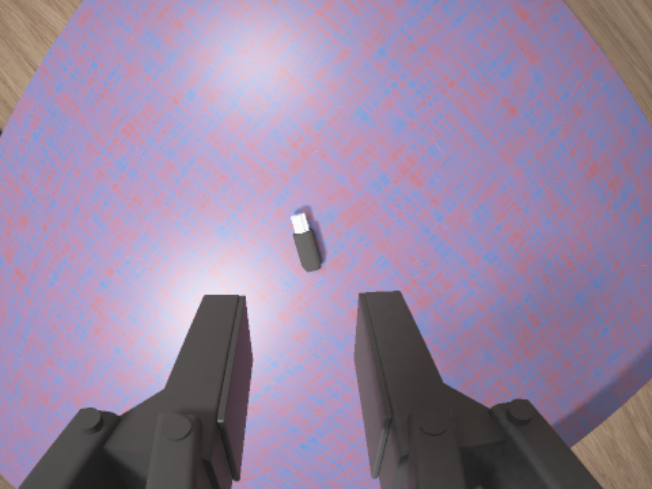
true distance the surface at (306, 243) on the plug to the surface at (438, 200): 11.8 centimeters.
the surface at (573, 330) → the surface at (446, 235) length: 18.1 centimeters.
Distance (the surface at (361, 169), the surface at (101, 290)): 29.1 centimeters.
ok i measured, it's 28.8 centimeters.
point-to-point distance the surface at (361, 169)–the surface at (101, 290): 28.8 centimeters.
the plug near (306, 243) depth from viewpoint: 34 centimeters.
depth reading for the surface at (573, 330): 36.3 centimeters.
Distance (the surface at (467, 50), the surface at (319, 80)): 12.7 centimeters.
